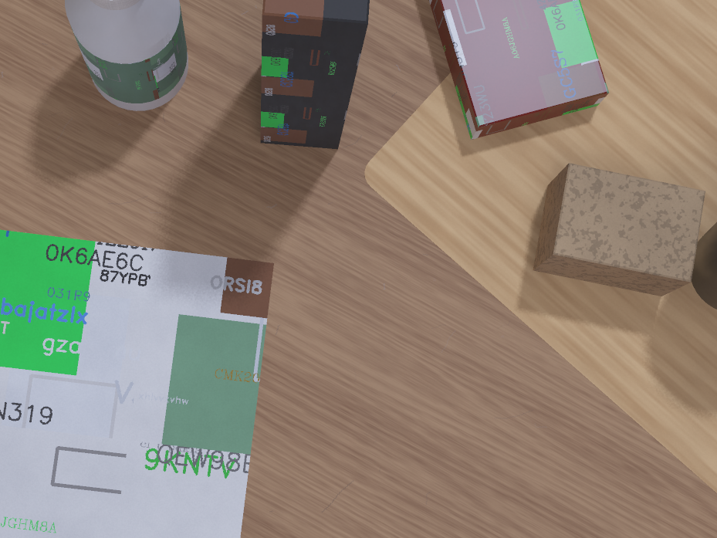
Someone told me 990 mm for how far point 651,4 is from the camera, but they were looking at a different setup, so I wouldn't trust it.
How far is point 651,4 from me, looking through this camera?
783 mm

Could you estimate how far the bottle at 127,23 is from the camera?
642 mm

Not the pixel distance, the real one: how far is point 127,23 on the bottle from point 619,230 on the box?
251 mm

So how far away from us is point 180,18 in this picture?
684 mm

